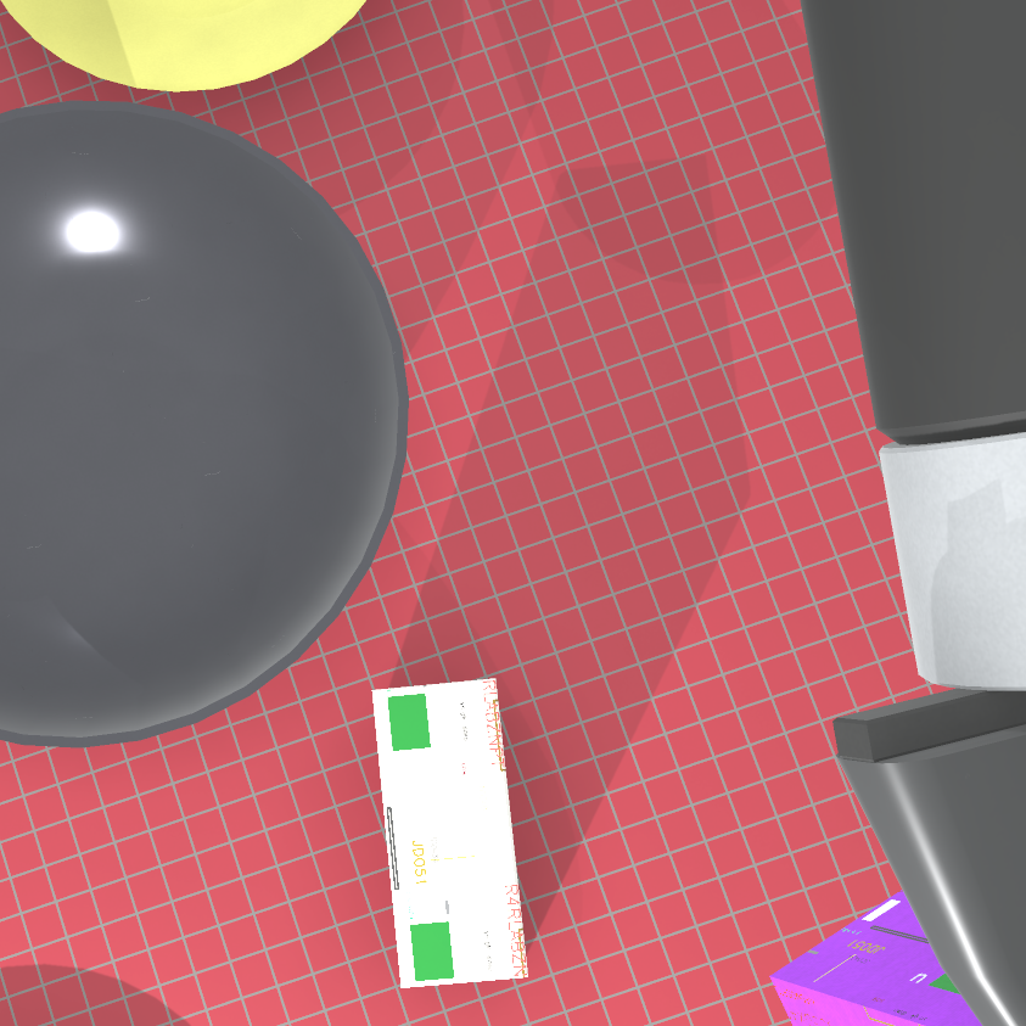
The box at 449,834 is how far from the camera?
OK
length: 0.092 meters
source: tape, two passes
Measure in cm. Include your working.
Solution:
True span = 9.2 cm, as given
Endpoints: (435, 685), (464, 981)
Span in the image = √((464 − 435)² + (981 − 685)²) = 297 px
Focal length ≈ 2170 px
Depth = focal length × true span / span in the image = 2170 × 9.2 / 297 = 67.2 cm
